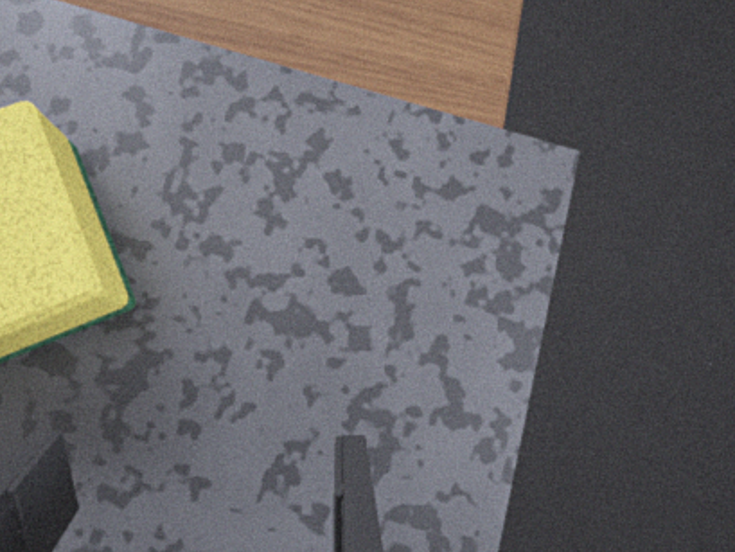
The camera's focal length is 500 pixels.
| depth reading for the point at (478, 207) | 7 in |
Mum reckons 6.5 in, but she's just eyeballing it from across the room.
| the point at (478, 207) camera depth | 7 in |
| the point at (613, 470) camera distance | 33.1 in |
